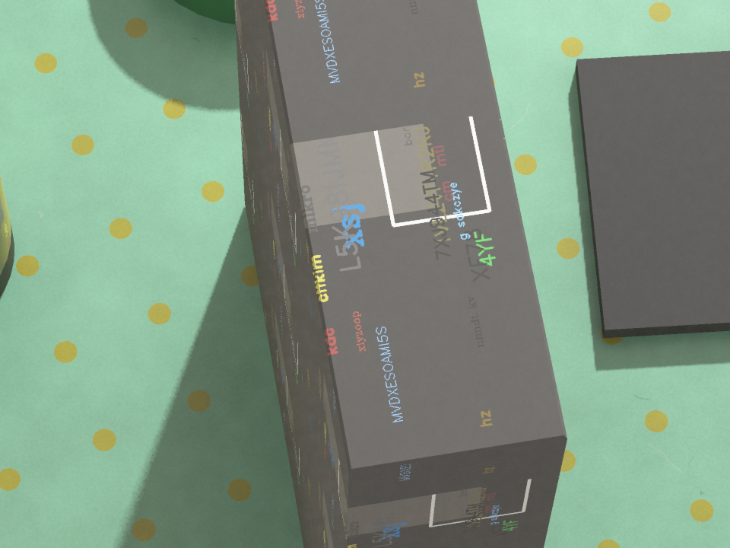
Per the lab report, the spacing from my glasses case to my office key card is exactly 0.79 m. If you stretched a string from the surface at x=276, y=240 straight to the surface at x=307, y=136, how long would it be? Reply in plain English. Around 0.141 m, point to point.
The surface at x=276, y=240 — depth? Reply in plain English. Close to 0.952 m.
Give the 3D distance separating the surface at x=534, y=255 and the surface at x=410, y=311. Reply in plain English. The distance is about 0.33 m.
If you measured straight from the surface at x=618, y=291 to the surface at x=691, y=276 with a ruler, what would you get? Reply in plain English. Somewhere around 0.026 m.
